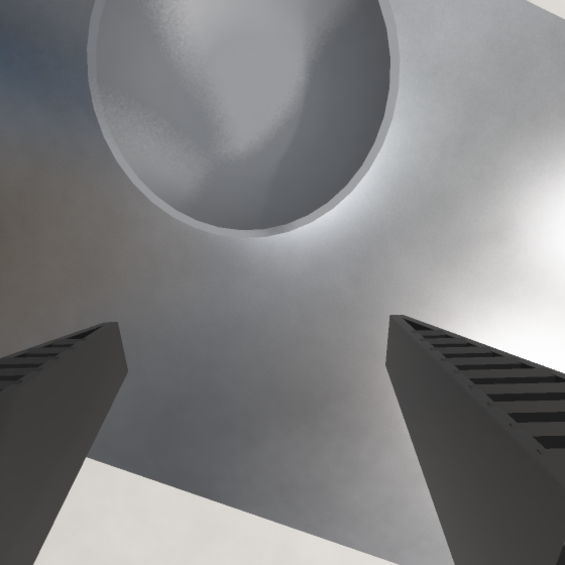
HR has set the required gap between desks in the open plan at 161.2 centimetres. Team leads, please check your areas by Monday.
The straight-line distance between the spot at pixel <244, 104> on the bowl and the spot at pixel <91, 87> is 5.4 centimetres.
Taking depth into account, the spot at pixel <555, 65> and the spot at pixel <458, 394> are 14.6 centimetres apart.
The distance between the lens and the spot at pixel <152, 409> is 19.8 centimetres.
